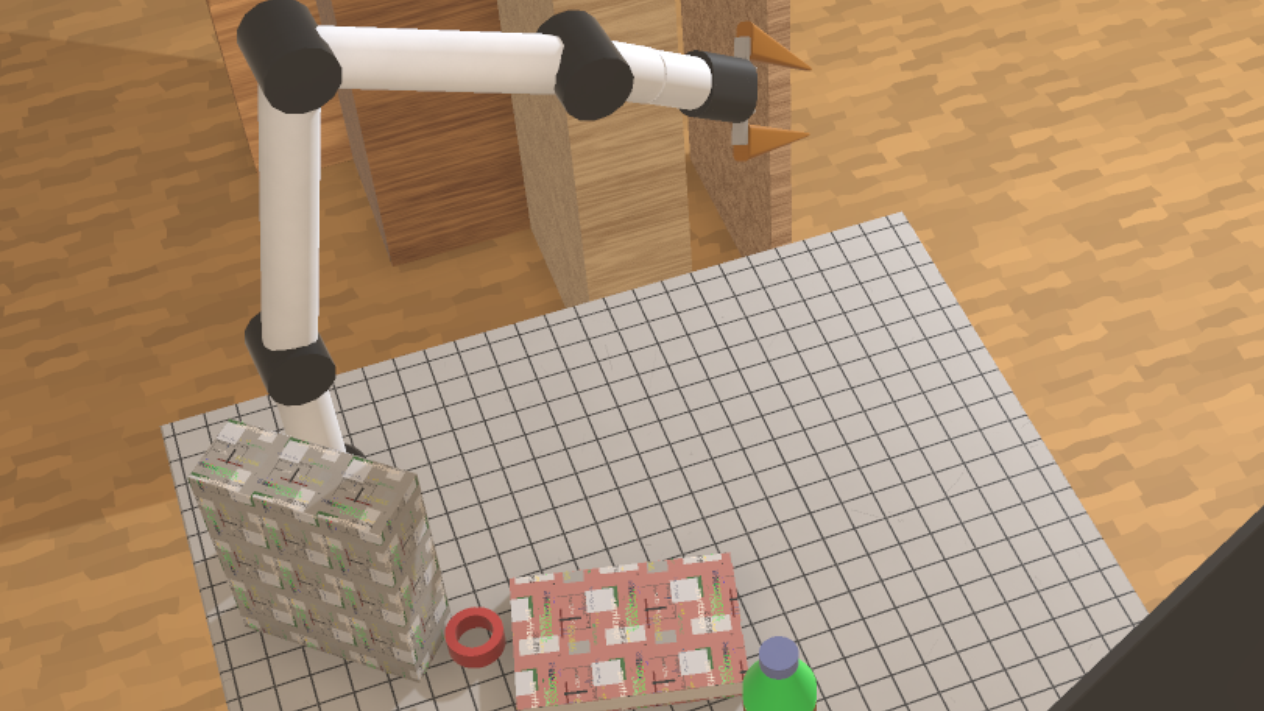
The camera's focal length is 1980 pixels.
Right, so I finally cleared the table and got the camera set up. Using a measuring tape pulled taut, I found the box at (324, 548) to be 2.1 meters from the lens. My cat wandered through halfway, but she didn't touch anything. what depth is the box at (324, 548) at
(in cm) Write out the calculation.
Depth ≈ 210.0 cm (as stated)
Answer: 210.0 cm
